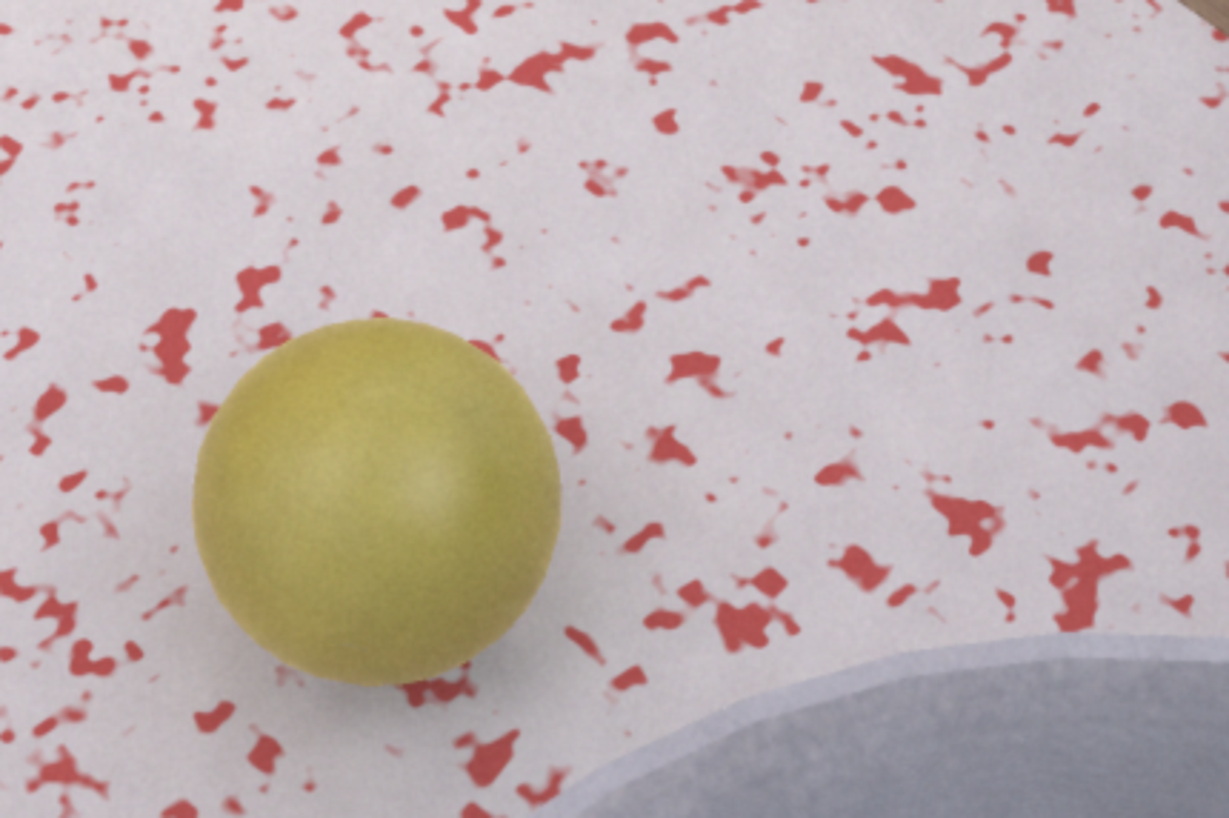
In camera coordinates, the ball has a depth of 34.3 centimeters.
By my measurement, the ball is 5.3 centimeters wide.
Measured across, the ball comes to 5.3 centimeters.
